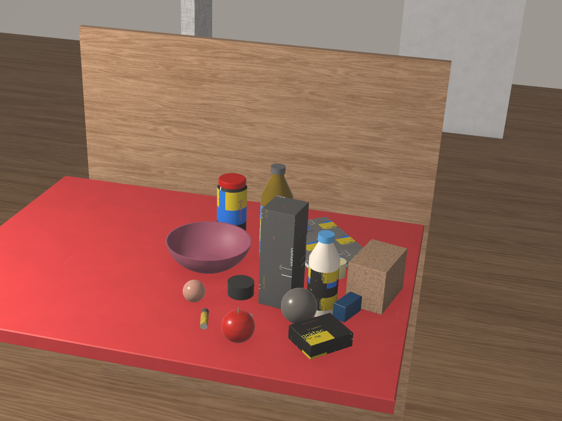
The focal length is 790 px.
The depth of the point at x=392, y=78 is 1.88 metres.
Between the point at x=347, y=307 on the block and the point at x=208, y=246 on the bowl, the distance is 0.38 metres.
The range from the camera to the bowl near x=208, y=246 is 1.69 metres.
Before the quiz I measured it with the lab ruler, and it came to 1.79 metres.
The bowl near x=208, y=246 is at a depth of 1.79 metres.
